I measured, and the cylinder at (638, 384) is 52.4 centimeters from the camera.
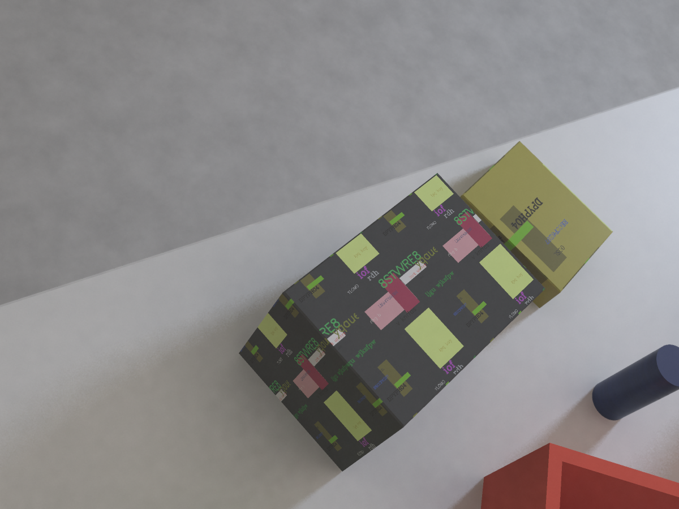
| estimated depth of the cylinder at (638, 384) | 52.4 centimeters |
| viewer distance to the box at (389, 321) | 44.3 centimeters |
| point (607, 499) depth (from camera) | 48.9 centimeters |
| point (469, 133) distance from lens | 154.4 centimeters |
